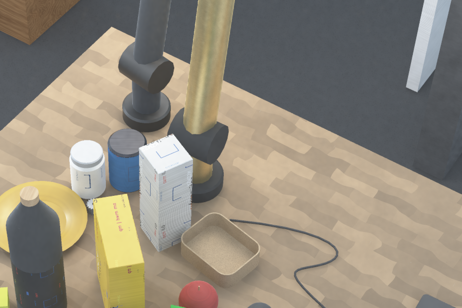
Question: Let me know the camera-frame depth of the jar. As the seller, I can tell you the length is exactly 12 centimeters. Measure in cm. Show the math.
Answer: Actual size ≈ 12.0 cm, as given
Opposite edges: (85, 140), (90, 198)
Size in the image = √((90 − 85)² + (198 − 140)²) = 58 px
Focal length ≈ 1240 px
Distance = focal length × actual size ÷ size in the image = 1240 × 12.0 ÷ 58 = 256.6 cm
